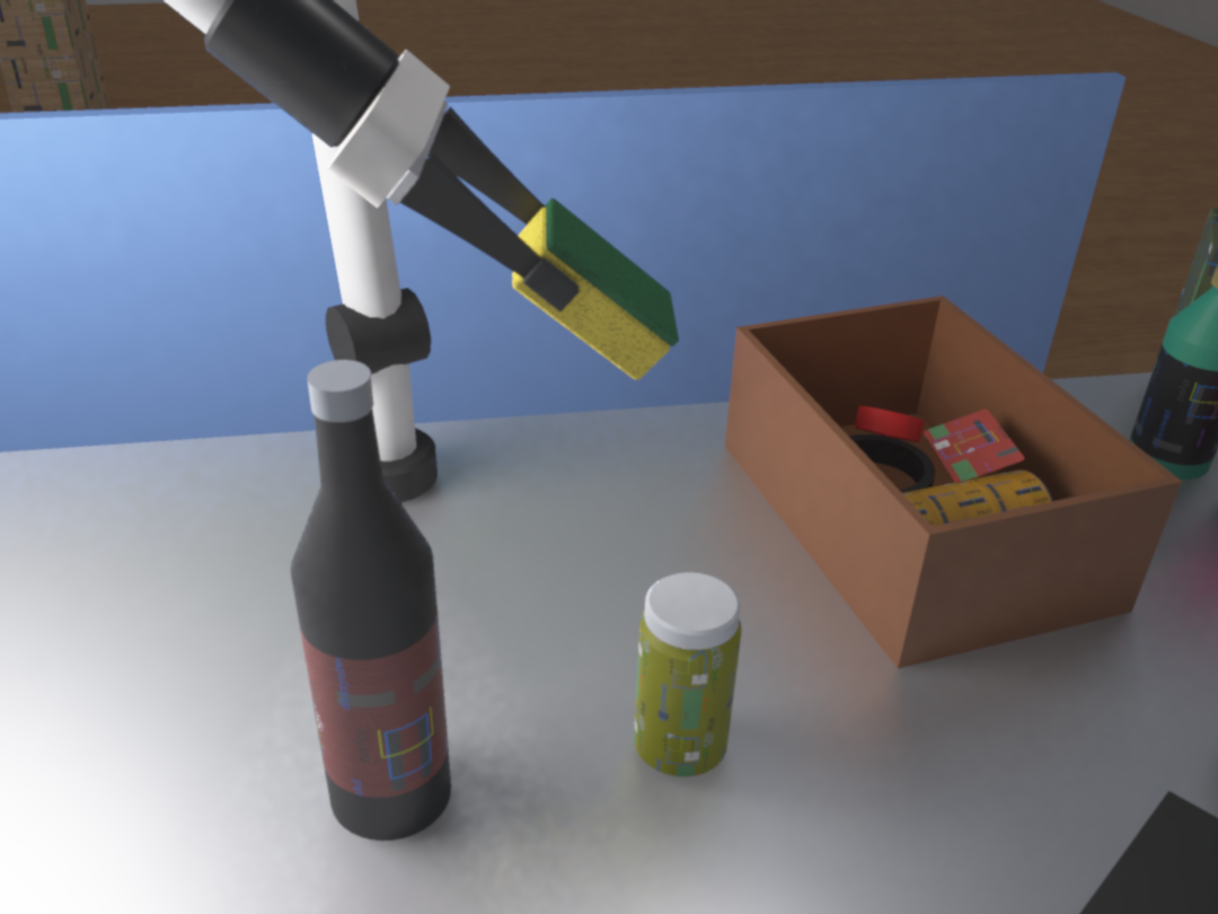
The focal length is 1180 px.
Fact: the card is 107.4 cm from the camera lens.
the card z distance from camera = 107.4 cm.
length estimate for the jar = 15.2 cm.
